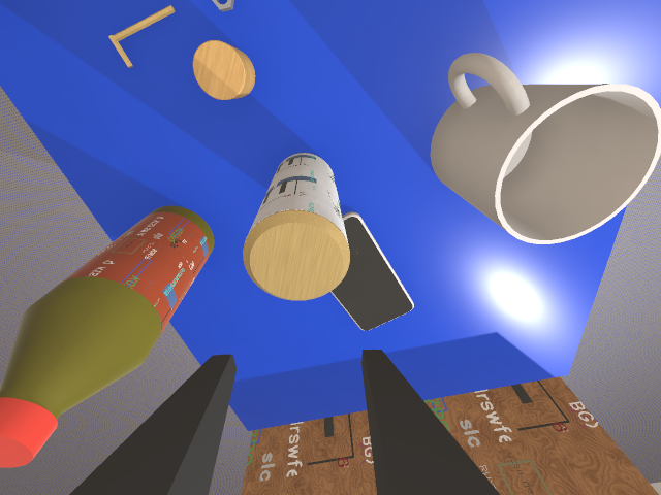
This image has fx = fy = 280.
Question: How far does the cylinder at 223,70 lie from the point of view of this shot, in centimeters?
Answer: 17.6

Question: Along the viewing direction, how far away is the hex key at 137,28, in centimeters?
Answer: 18.9

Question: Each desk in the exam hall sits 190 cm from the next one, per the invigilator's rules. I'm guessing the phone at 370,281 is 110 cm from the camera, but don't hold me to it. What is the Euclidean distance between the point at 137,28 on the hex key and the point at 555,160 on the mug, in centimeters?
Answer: 31.5

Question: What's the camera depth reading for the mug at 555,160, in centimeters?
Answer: 21.4

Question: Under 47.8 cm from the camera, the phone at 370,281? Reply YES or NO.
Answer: YES

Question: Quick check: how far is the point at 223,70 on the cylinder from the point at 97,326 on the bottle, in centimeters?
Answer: 16.5

